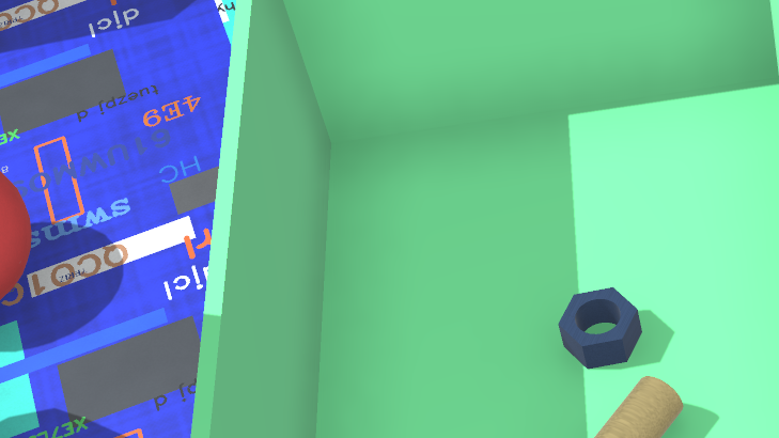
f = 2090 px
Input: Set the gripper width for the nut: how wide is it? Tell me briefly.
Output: For the nut, the width is 2.9 cm.
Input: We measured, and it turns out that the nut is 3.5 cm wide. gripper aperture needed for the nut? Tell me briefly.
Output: For the nut, the width is 3.5 cm.
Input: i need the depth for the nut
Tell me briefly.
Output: In camera coordinates, the nut has a depth of 94.6 cm.
